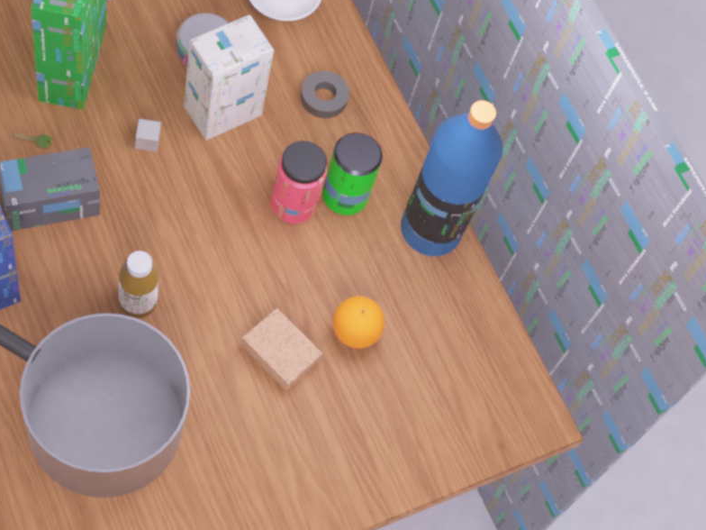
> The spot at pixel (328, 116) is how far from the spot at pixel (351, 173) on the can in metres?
0.2 m
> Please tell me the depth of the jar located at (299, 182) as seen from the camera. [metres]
1.9 m
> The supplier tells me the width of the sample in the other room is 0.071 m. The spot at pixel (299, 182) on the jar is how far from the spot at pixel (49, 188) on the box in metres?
0.3 m
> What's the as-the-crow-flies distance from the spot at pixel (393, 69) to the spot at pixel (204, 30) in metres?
0.4 m
